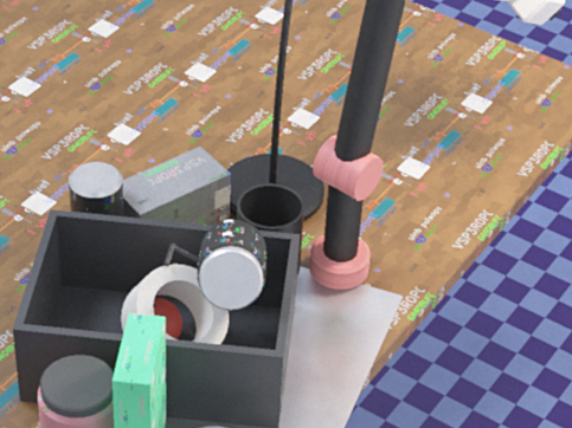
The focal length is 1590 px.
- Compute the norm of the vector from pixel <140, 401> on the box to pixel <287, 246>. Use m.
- about 0.32 m
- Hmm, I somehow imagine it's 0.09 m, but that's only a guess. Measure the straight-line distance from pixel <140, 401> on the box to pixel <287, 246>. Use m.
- about 0.32 m
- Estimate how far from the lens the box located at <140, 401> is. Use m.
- about 1.64 m
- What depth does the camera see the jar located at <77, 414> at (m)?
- about 1.69 m
